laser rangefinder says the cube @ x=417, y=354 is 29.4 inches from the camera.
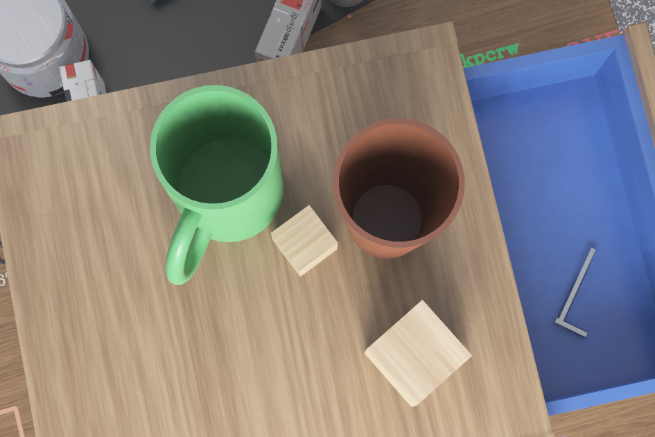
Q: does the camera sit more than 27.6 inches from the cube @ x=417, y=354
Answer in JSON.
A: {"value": true}
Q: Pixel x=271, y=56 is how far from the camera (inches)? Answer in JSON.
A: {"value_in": 46.3}
